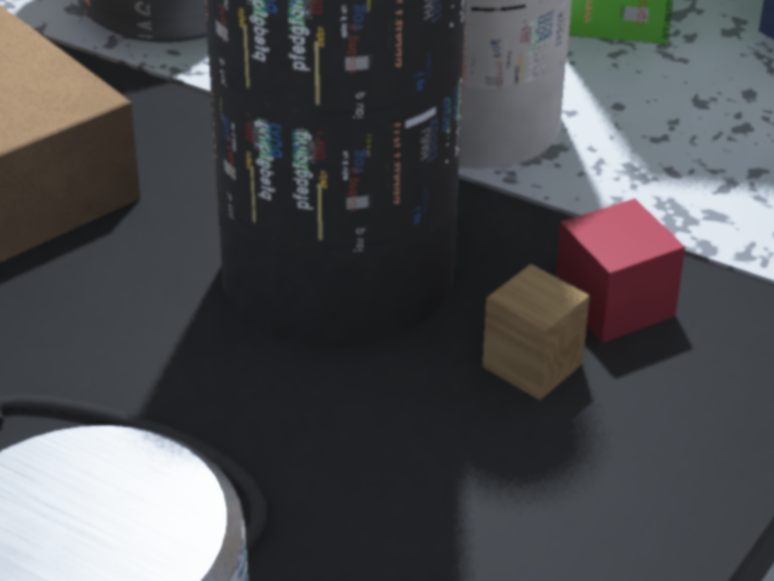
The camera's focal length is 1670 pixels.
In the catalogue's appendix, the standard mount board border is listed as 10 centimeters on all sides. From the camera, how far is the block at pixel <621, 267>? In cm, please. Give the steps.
Physical span ≈ 4.4 cm
Edge pixels: (572, 285), (682, 244)
Span in pixels = √((682 − 572)² + (285 − 244)²) = 117 px
Distance = focal length × physical span / span in pixels = 1670 × 4.4 / 117 = 62.8 cm
